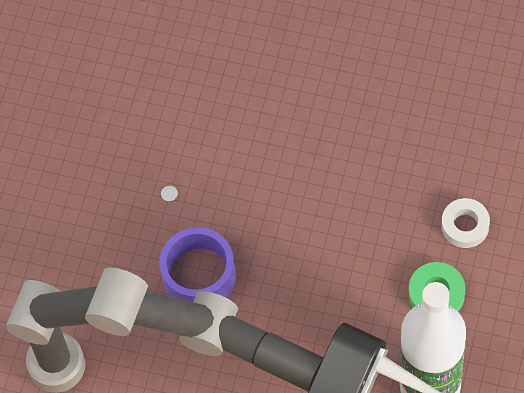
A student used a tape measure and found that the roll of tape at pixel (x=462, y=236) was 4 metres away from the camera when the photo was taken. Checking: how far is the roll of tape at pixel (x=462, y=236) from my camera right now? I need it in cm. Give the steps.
Depth ≈ 400.0 cm (your figure)
No estimate is needed, so the answer is 400.0 cm.
